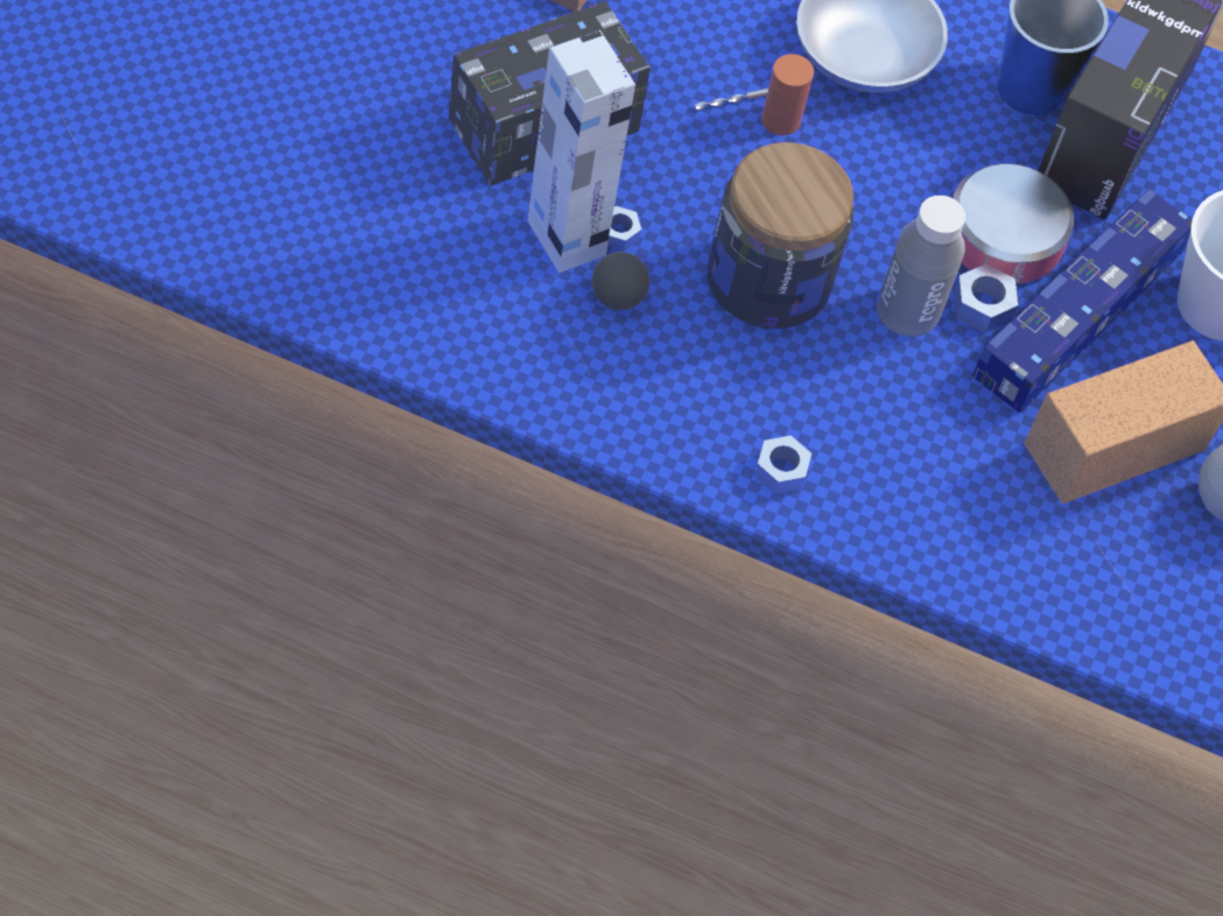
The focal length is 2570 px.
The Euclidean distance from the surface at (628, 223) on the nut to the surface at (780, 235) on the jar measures 0.15 metres.
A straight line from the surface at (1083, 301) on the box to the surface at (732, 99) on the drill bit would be 0.3 metres long.
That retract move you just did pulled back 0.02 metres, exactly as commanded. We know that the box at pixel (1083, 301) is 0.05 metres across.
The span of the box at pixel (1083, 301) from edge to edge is 0.05 metres.
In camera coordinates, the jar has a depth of 1.8 metres.
